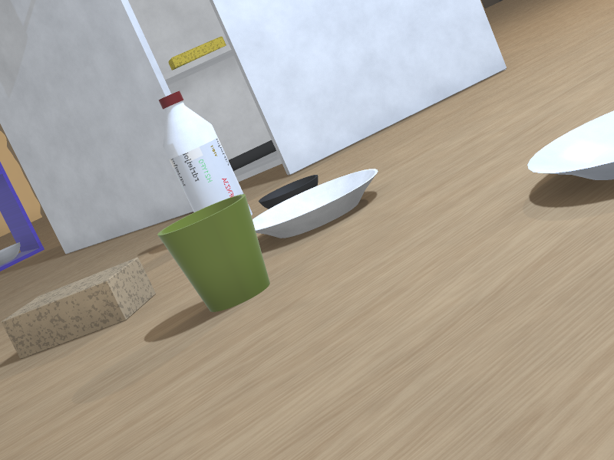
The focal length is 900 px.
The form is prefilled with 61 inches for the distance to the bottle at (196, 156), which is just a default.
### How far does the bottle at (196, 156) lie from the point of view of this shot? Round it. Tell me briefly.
Somewhere near 45 inches.

